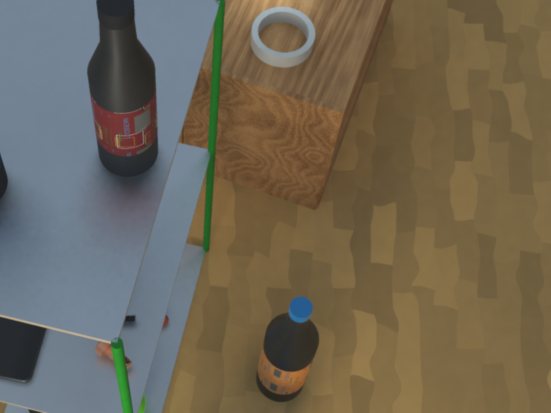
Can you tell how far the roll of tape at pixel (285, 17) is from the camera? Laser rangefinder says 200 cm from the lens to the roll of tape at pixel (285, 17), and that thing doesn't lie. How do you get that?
Depth ≈ 200.0 cm (given)
Answer: 200.0 cm
